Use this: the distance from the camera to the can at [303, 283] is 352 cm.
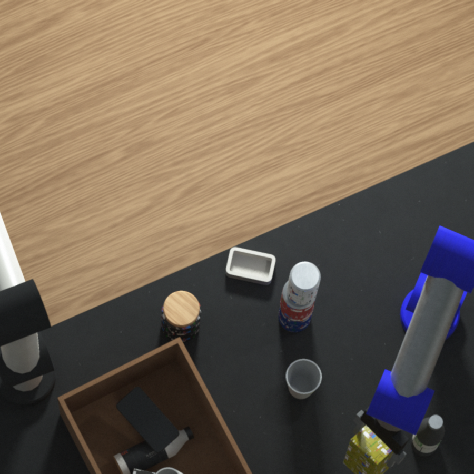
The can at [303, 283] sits 352 cm from the camera.
